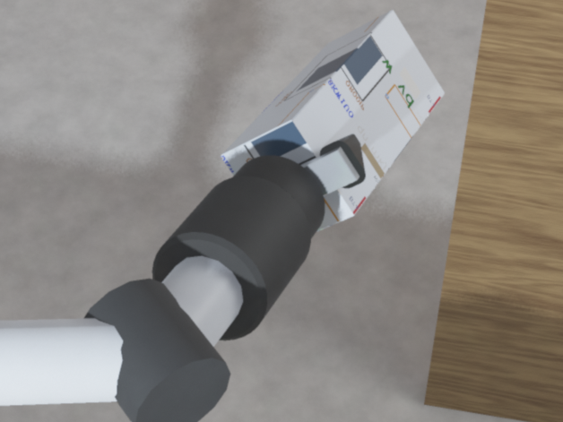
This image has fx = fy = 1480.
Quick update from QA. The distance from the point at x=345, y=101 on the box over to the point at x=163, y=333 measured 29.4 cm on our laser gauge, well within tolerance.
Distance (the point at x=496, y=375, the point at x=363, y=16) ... 102.3 cm
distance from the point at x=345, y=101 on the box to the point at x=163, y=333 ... 29.4 cm
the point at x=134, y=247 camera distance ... 269.2 cm
